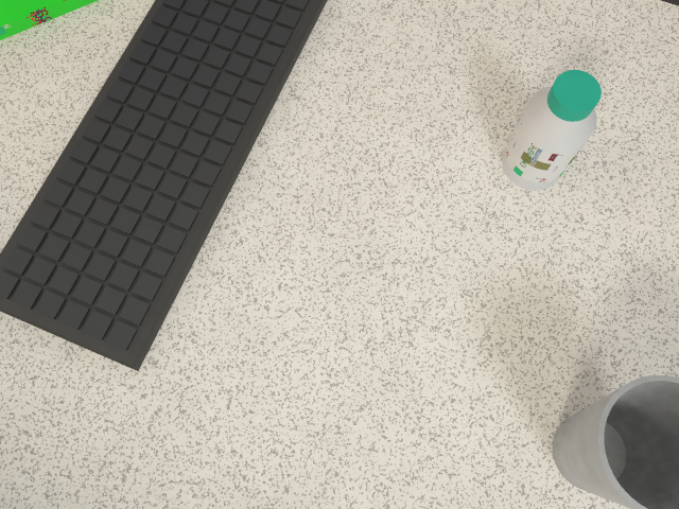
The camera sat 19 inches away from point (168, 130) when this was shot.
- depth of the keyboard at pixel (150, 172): 18.6 inches
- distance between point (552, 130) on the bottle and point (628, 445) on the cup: 8.3 inches
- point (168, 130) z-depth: 19 inches
